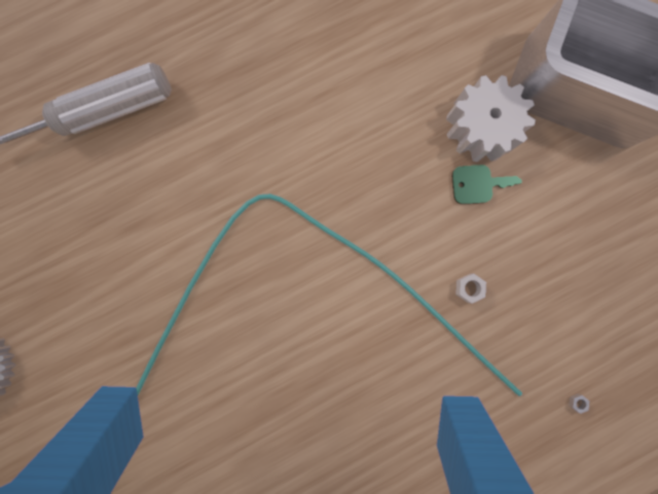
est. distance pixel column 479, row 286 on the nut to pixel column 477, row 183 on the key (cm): 7
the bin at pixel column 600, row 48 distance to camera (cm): 28
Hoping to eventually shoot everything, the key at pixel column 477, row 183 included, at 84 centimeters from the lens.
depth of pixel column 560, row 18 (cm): 25
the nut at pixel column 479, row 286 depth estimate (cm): 28
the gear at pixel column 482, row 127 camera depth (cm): 27
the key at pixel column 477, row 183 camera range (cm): 29
